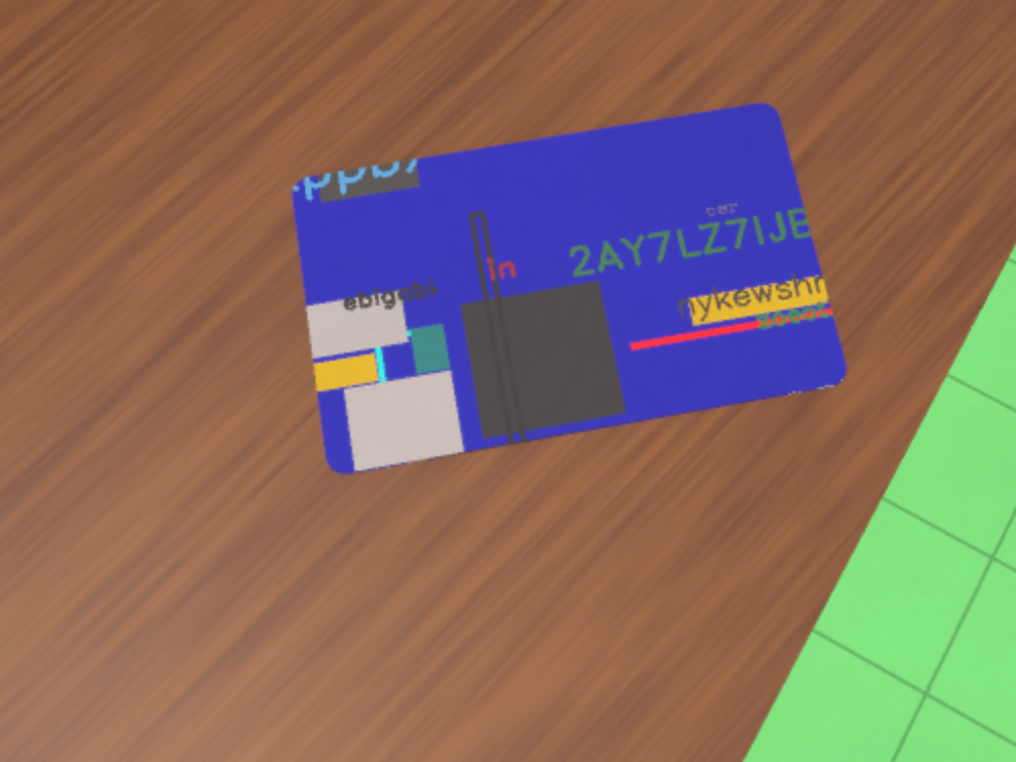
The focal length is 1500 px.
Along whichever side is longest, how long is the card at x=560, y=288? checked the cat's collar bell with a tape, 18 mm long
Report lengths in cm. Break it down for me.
Depth ≈ 25.2 cm
Edges: (311, 328), (810, 239)
Size in pixels = √((810 - 311)² + (328 - 239)²) = 507 px
Real size = depth × size in pixels / focal length = 25.2 × 507 / 1500 = 8.5 cm
